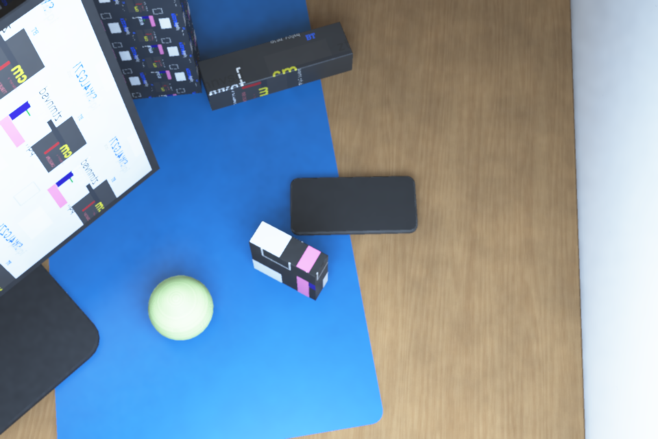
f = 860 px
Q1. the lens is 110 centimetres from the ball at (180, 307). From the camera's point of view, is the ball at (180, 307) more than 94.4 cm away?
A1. Yes

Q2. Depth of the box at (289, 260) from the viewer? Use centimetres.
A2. 110.3 cm

